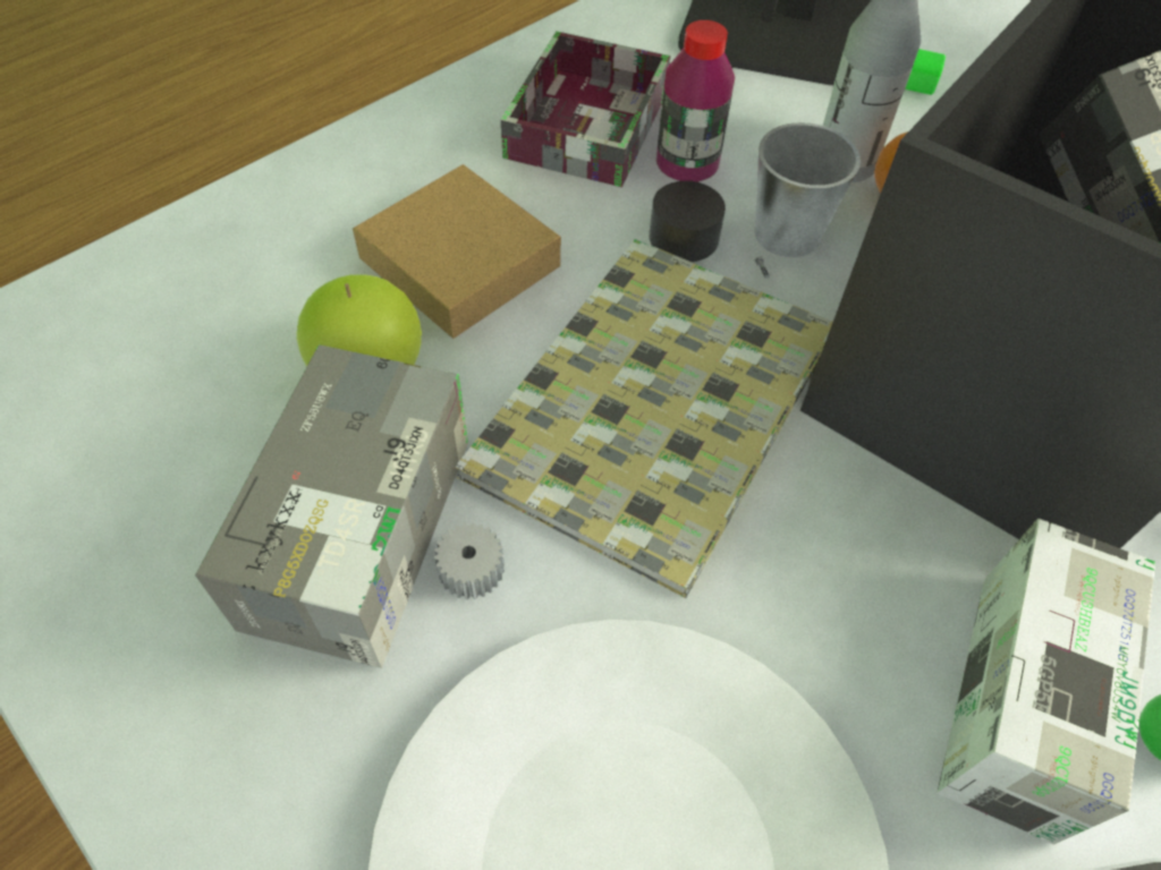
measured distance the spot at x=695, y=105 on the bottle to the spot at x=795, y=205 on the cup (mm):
114
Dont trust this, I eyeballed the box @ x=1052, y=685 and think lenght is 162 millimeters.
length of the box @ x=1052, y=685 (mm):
153
